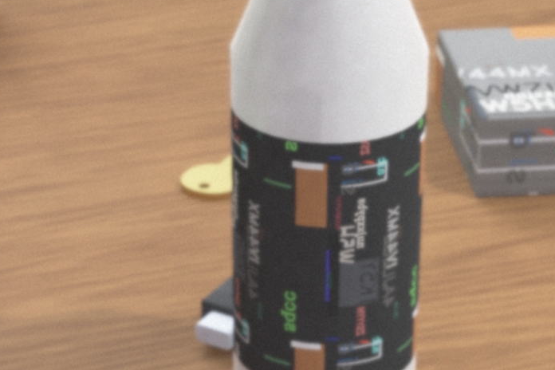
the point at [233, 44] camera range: 0.468 metres
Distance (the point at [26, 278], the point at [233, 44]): 0.136 metres
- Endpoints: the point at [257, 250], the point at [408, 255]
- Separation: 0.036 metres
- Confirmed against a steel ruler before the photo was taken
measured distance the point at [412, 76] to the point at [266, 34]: 0.034 metres
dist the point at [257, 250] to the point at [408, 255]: 0.036 metres
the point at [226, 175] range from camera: 0.582 metres
